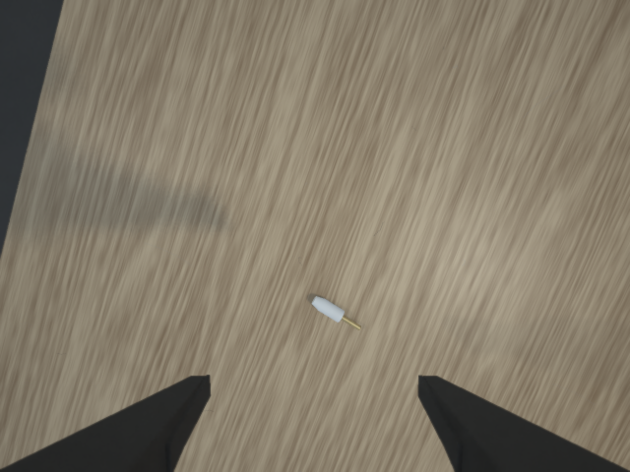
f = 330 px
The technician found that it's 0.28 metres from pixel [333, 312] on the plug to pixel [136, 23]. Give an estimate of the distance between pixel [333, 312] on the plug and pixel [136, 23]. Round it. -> Based on your figure, 0.28 metres.
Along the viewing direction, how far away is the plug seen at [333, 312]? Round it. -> It's 0.28 metres away.
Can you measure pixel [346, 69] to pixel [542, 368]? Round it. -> 0.31 metres
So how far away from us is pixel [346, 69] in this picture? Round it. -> The camera is 0.26 metres from pixel [346, 69].
